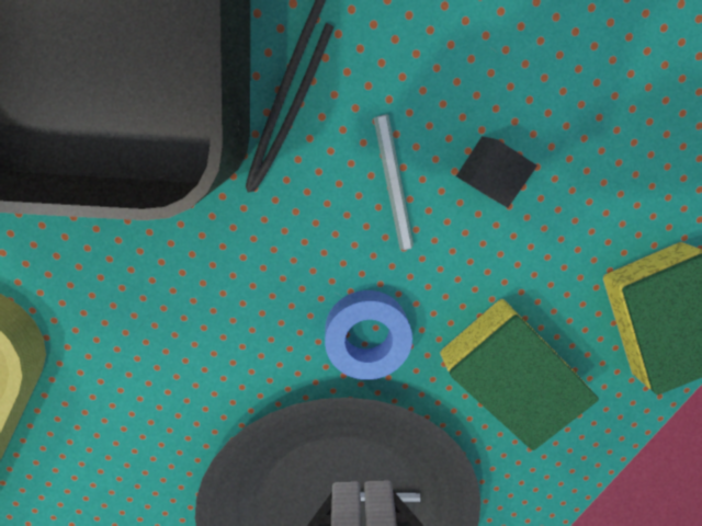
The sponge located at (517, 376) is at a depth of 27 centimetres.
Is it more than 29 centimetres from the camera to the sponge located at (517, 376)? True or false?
false
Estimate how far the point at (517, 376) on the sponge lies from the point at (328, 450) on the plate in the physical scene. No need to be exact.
approximately 13 centimetres
